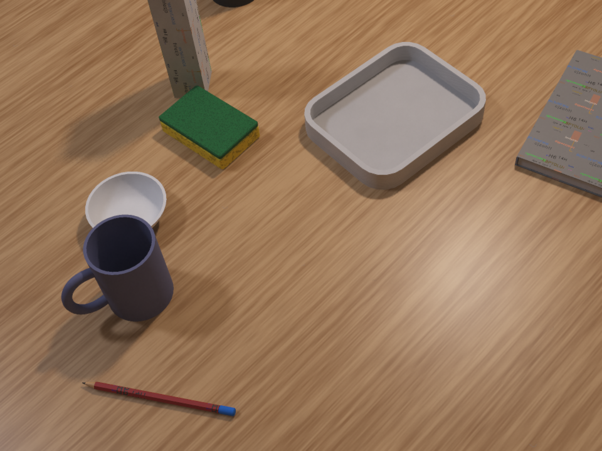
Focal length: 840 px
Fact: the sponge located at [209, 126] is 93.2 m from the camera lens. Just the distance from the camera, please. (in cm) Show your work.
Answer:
93.2 m can't be right, so I'll go by the picture.
Actual span ≈ 6.7 cm
Edges: (193, 150), (225, 102)
Span in the image = √((225 − 193)² + (150 − 102)²) = 58 px
Distance from the camera = focal length × actual span / span in the image = 840 × 6.7 / 58 = 97.0 cm
